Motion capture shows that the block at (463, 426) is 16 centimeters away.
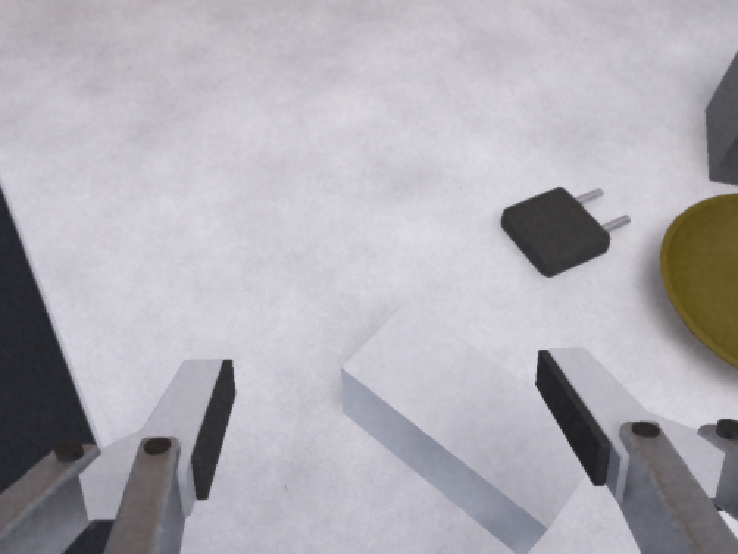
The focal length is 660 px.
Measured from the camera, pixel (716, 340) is 20 centimeters away.
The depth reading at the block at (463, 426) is 16 centimeters.
